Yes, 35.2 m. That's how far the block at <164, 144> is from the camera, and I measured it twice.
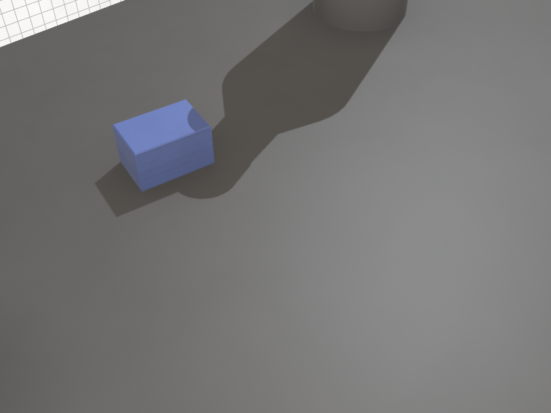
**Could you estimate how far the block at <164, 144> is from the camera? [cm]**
I think there's been a mix-up: it looks like 35.2 centimetres, not 35.2 m.

